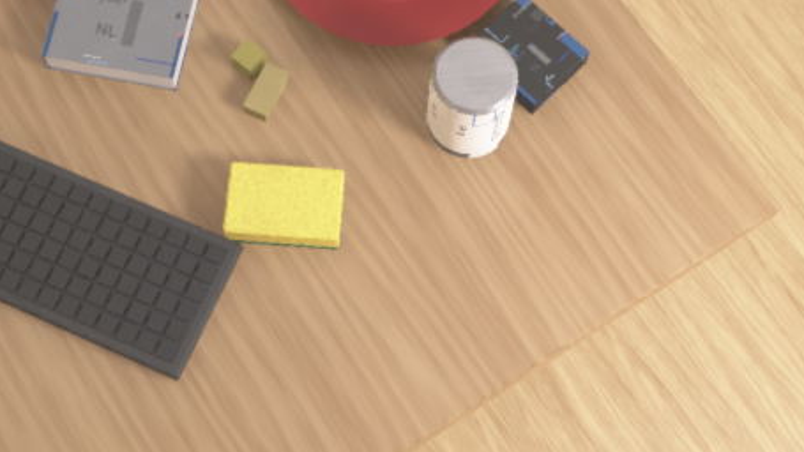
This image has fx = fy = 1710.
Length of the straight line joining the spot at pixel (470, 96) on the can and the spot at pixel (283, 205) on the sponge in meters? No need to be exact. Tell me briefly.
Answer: It's about 0.2 m.
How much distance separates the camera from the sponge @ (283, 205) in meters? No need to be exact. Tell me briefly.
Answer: Its depth is about 1.5 m.
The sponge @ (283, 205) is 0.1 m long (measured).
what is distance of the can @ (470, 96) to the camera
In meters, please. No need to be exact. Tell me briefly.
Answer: 1.4 m.
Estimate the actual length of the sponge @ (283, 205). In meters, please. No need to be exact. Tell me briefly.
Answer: You said it's 0.1 m.
